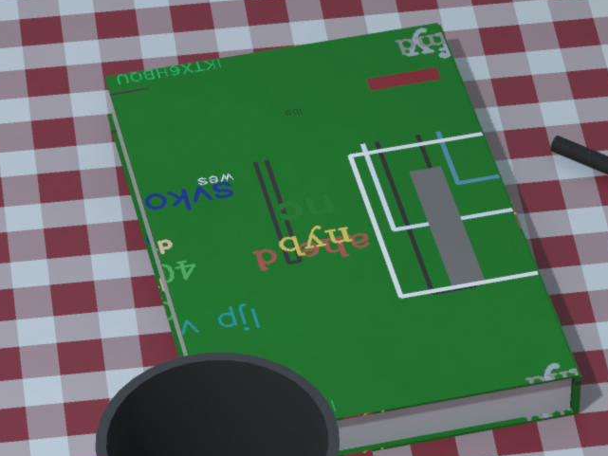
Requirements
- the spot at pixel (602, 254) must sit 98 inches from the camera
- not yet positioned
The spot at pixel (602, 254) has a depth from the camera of 48.3 inches.
